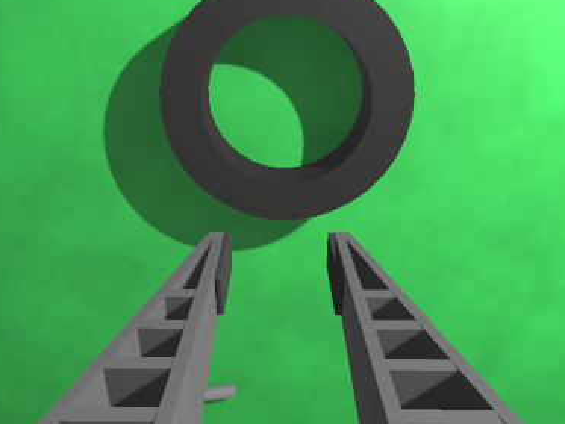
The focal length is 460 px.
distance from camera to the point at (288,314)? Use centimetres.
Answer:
27.7cm
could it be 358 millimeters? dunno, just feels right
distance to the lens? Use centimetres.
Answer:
27.7cm
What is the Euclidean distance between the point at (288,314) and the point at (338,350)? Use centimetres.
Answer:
4cm
